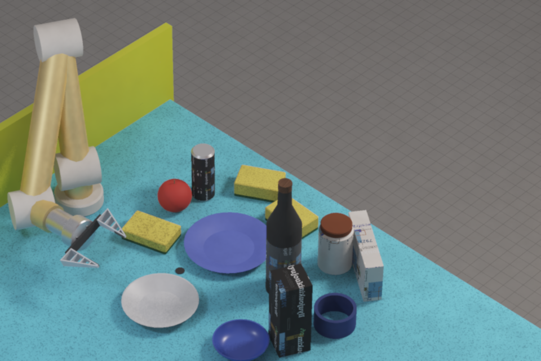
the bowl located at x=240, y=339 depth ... 4.49 m
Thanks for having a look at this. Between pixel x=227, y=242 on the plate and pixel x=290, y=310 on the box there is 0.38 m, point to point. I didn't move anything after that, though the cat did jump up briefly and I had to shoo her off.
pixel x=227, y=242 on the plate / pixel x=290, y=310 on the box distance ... 0.38 m
